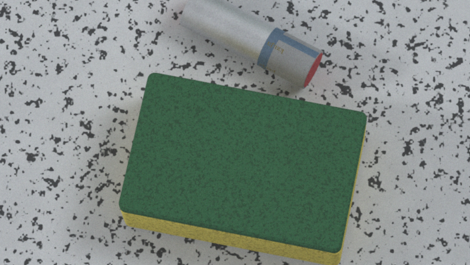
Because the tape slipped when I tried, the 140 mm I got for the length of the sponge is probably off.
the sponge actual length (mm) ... 108
